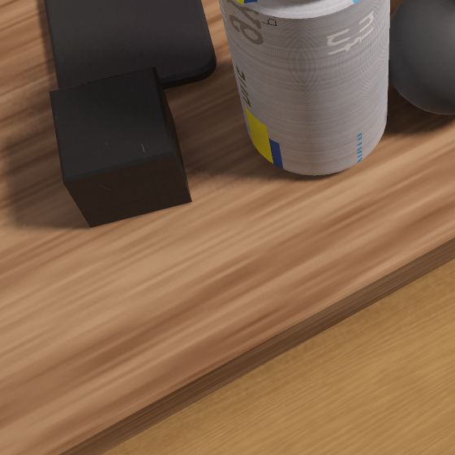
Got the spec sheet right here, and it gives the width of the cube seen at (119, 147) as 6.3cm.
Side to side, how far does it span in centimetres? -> 6.3cm
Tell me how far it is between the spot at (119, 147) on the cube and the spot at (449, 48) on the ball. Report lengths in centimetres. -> 18.9cm
